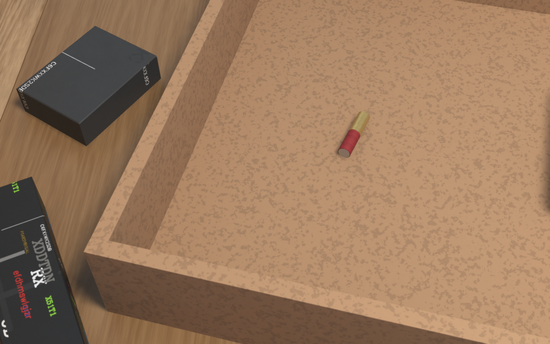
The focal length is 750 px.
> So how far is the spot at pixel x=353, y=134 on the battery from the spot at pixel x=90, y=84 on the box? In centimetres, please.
21.9cm
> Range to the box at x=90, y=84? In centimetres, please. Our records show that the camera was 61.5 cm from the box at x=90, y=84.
61.5cm
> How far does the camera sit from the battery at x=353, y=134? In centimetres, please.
59.5cm
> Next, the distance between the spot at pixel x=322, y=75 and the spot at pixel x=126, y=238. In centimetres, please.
24.7cm
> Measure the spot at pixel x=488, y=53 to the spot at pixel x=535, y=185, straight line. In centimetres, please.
14.8cm
